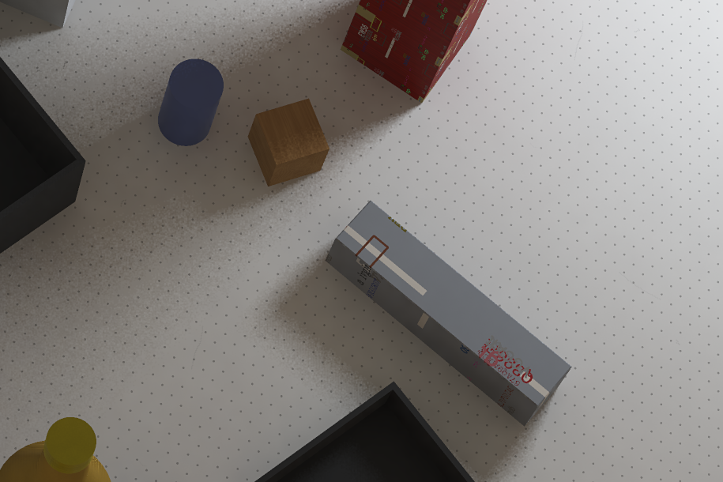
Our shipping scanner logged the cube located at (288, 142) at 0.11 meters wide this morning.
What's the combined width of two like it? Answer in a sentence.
That comes to 0.22 meters.
